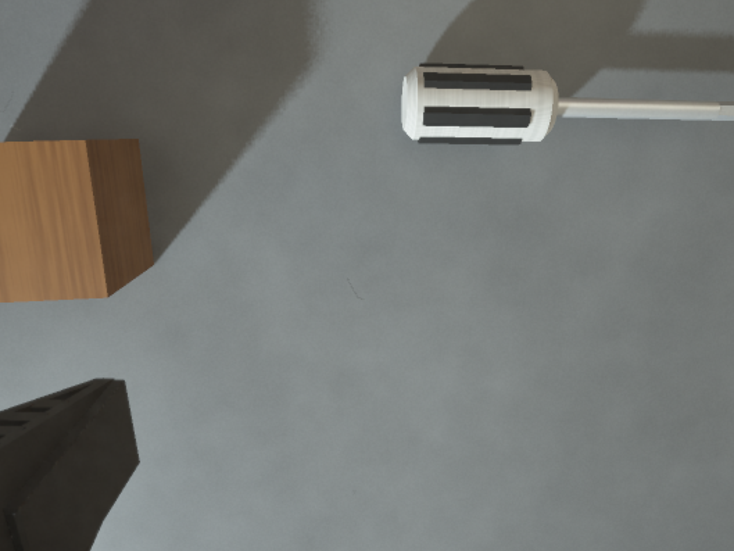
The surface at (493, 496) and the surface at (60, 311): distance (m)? 0.184 metres.
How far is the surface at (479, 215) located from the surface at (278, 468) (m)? 0.127 metres.
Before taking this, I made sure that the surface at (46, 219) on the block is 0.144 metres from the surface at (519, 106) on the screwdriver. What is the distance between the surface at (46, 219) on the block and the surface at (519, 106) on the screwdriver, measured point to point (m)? 0.144 metres.
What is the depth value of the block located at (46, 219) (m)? 0.17 metres.
